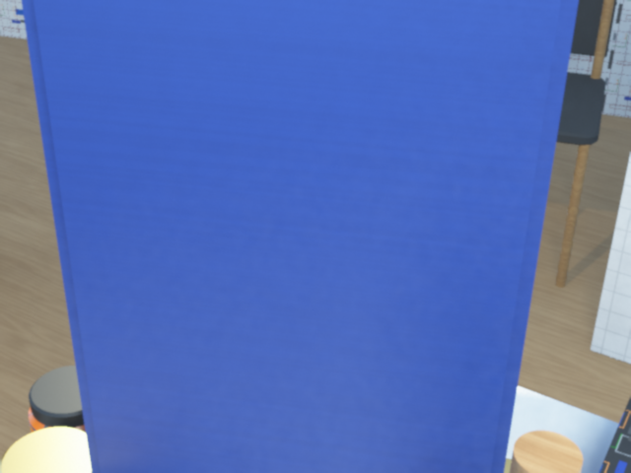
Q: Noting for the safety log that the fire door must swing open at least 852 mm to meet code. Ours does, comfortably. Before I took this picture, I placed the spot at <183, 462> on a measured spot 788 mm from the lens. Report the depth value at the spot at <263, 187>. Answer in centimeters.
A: 64.1 cm
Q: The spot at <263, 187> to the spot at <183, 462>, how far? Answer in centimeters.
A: 27 cm
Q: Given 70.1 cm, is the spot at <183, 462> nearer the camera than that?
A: no
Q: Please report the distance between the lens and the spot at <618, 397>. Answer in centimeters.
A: 284.7 cm
